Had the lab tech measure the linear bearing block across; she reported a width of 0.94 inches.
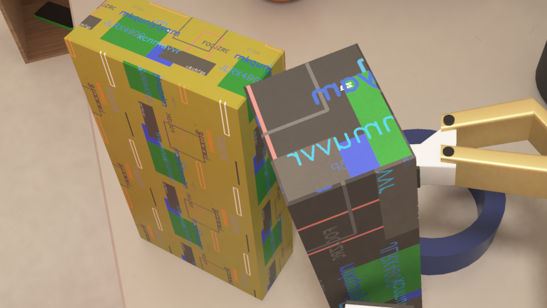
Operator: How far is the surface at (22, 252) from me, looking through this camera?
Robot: 56.3 inches
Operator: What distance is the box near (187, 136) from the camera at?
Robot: 12.4 inches
